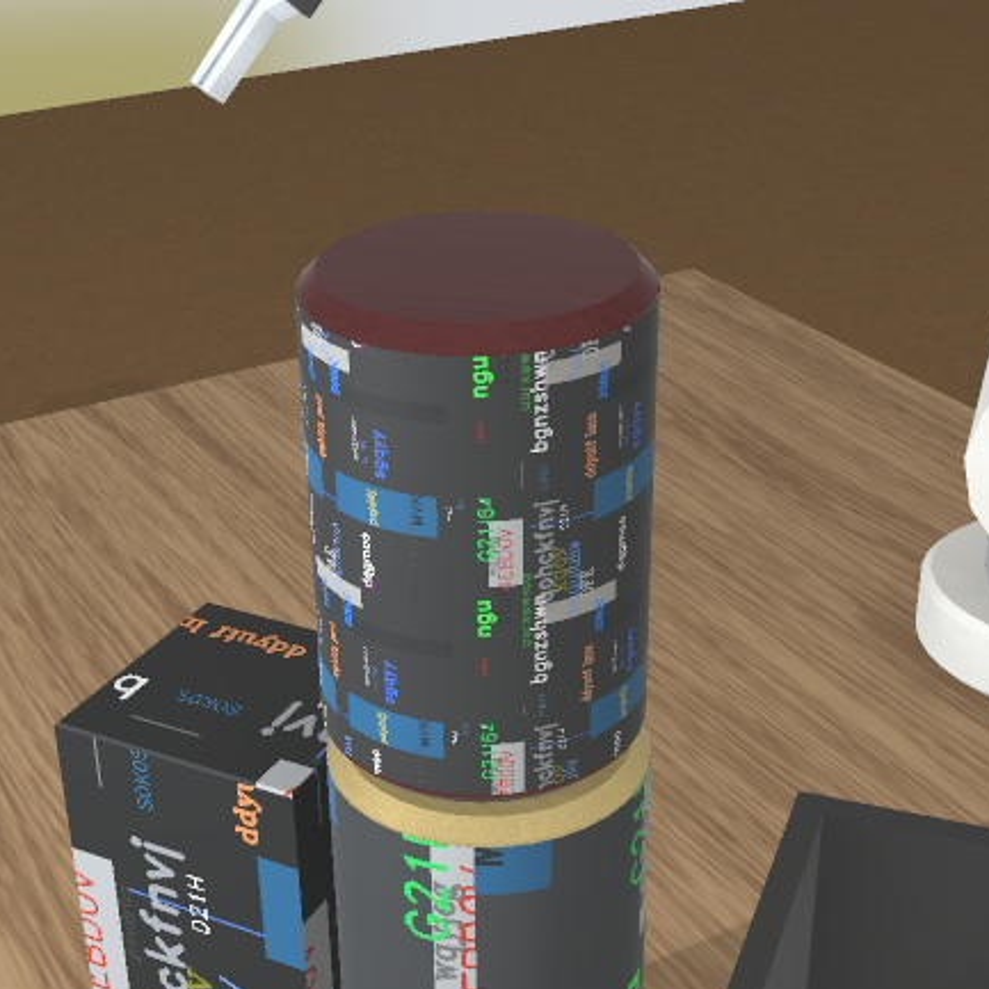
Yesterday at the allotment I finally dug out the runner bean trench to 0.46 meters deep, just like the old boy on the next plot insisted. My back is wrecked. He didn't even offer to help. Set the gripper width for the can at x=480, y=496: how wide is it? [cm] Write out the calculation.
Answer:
Distance ≈ 38.7 cm
Edges: (309, 505), (652, 505)
Span in the image = 652 - 309 = 343 px
Focal length ≈ 1870 px
Actual span = distance · span in the image / focal length = 38.7 · 343 / 1870 = 7.1 cm
